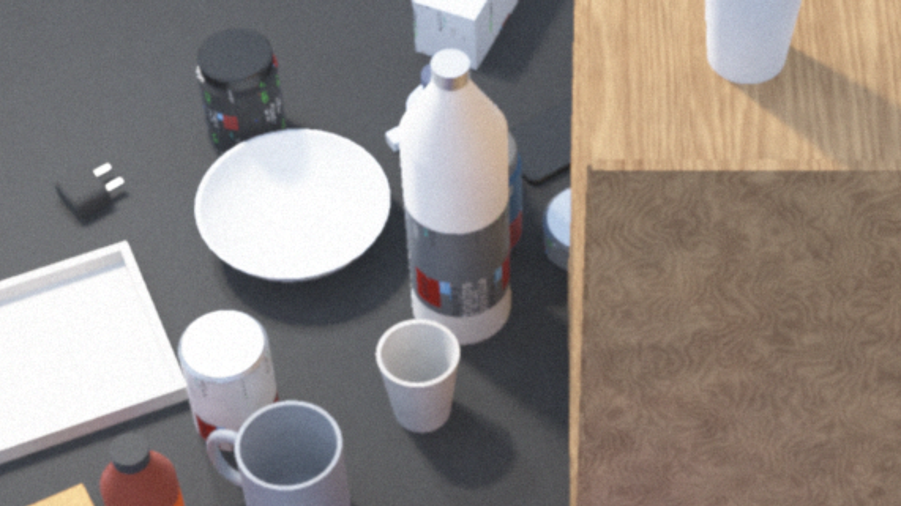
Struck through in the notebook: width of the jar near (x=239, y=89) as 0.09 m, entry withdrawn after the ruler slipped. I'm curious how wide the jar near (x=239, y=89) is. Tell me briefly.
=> roughly 0.07 m
